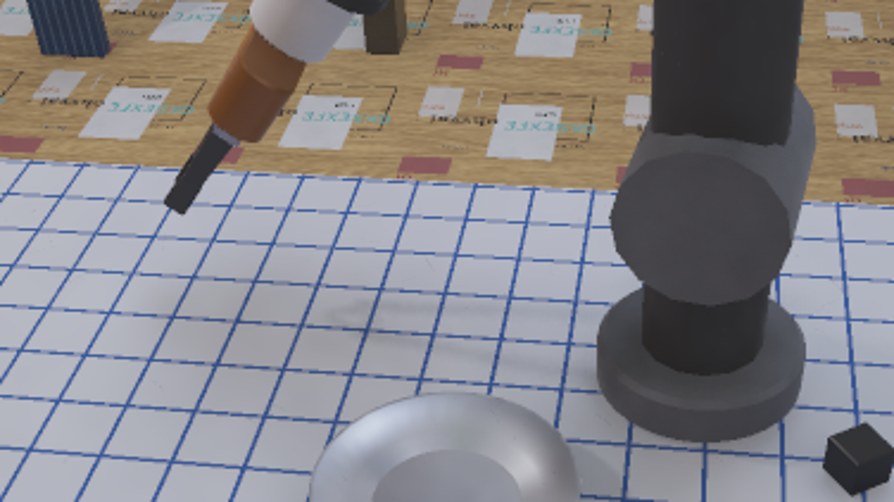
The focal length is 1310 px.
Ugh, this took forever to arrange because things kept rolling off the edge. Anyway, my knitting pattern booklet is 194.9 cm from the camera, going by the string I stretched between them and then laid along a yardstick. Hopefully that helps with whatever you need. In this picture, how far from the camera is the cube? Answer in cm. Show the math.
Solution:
True span ≈ 4.0 cm
Opposite edges: (835, 435), (882, 482)
Apparent span = √((882 − 835)² + (482 − 435)²) = 66 px
Distance = focal length × true span / apparent span = 1310 × 4.0 / 66 = 79.4 cm
